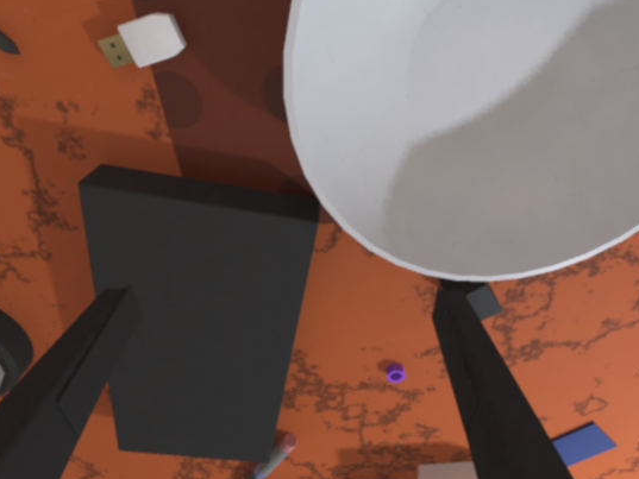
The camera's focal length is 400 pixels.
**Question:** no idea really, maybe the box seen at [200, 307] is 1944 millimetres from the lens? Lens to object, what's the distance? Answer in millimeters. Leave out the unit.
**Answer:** 236

